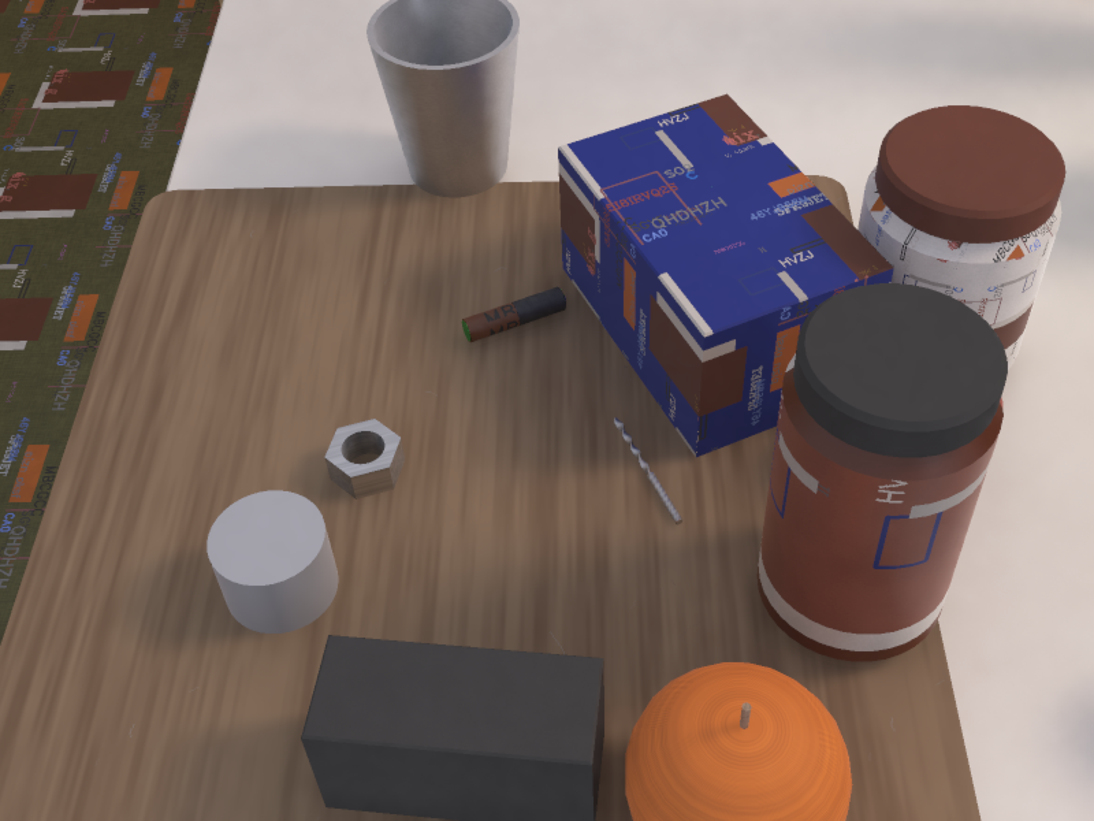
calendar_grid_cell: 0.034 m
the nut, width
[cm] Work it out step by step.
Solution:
Depth ≈ 50.4 cm
Opposite edges: (329, 468), (402, 449)
Apparent span = √((402 − 329)² + (468 − 449)²) = 75 px
Focal length ≈ 1340 px
Actual span = depth × apparent span / focal length = 50.4 × 75 / 1340 = 2.8 cm
